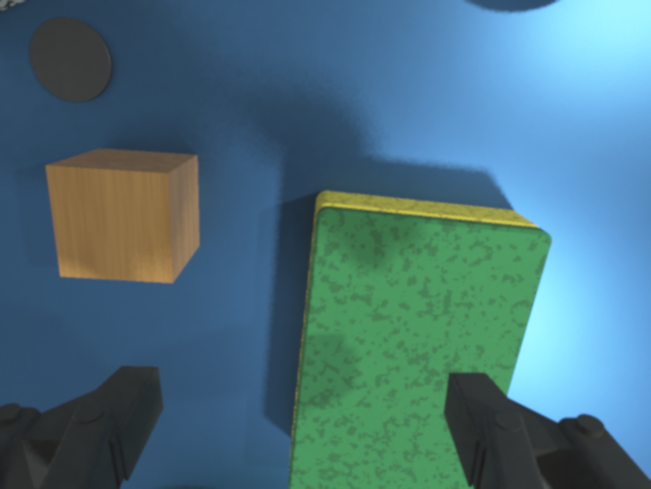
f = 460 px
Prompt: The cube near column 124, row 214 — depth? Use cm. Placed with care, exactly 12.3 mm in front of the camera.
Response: About 12.3 centimetres, going by the photo. Is 12.3 mm a typo?

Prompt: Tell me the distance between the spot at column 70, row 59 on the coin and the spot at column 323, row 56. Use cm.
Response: 7.5 centimetres

